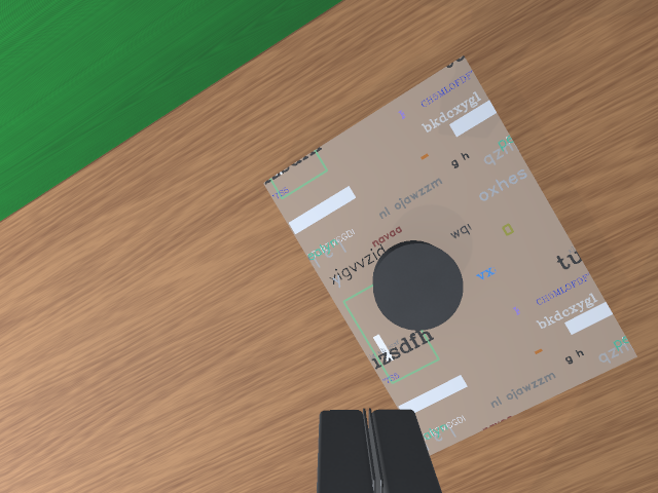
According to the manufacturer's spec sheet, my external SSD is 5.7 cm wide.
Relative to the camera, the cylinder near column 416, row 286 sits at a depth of 19.2 cm.
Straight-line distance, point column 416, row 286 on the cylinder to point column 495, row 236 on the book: 5.5 cm.
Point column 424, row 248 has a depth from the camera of 19 cm.
